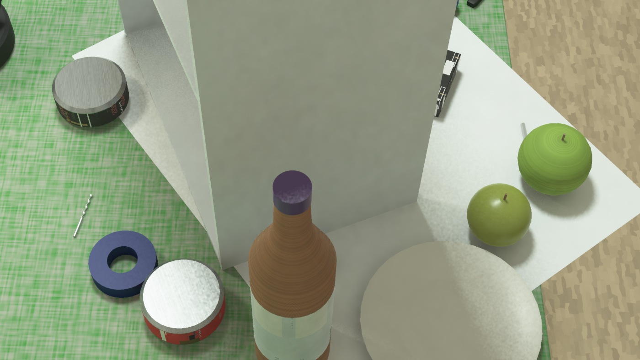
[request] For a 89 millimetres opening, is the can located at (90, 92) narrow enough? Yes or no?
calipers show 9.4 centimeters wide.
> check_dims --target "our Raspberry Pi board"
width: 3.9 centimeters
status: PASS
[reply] No
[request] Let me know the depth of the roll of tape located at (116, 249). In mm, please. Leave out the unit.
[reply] 1159
